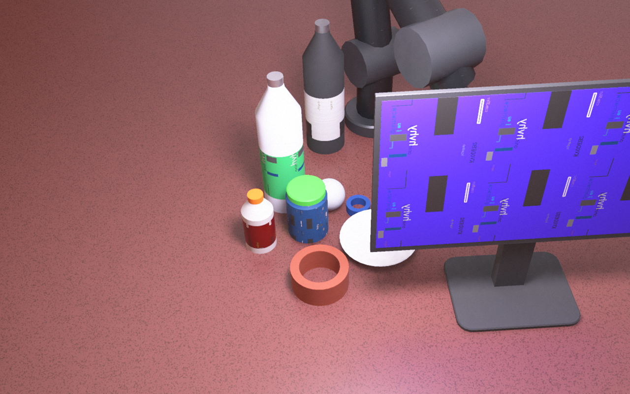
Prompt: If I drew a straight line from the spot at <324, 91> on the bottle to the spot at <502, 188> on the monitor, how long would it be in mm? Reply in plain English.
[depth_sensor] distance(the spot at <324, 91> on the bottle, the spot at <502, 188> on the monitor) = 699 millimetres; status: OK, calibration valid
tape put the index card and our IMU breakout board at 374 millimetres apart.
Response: 699 millimetres

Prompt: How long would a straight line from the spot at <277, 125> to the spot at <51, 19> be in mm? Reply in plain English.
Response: I get 1585 millimetres.

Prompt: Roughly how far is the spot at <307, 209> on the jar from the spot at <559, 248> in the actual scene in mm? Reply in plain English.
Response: It comes to 691 millimetres.

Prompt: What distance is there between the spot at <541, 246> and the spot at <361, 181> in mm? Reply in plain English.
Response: 547 millimetres

